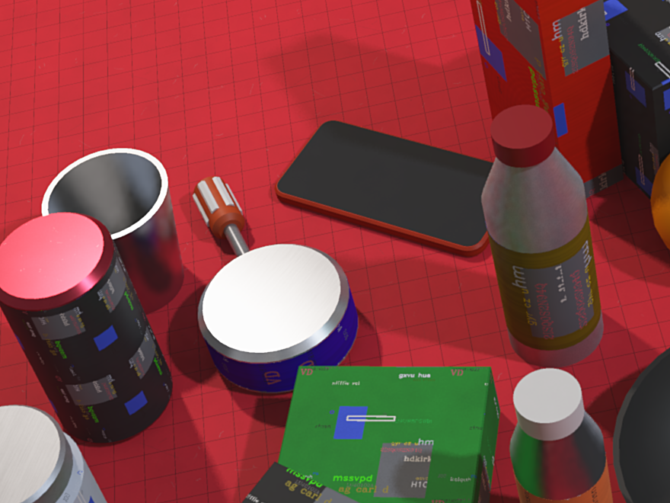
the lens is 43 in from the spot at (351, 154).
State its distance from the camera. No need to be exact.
43 in
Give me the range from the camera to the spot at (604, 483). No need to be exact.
Roughly 32 in
